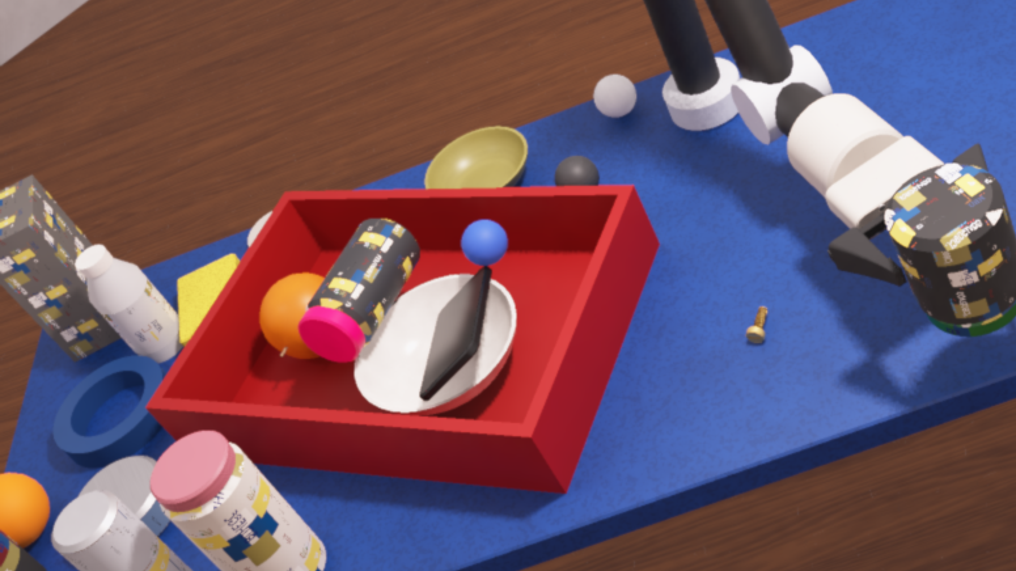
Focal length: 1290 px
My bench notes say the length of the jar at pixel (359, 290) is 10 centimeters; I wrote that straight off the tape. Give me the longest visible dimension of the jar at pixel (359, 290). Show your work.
Real size ≈ 10.0 cm (from the question)
Answer: 10.0 cm
